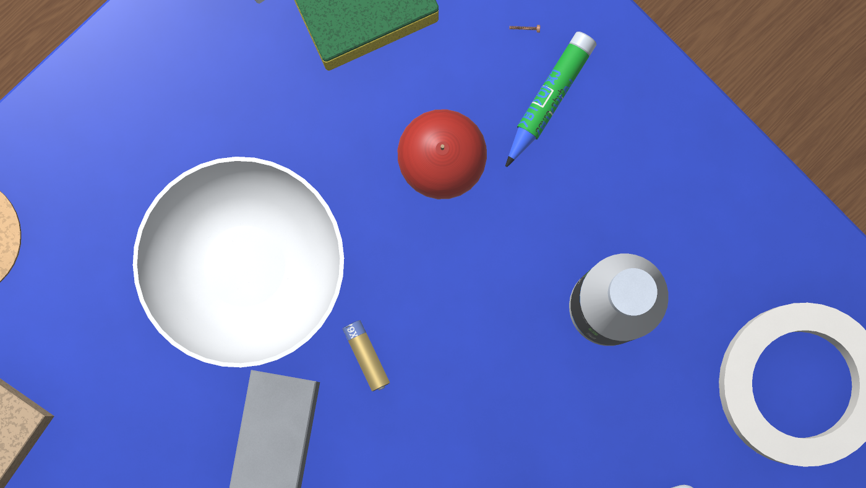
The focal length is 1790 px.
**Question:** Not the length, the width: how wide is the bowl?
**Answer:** 14.7 centimeters

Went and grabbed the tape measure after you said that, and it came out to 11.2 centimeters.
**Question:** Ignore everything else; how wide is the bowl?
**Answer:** 11.2 centimeters

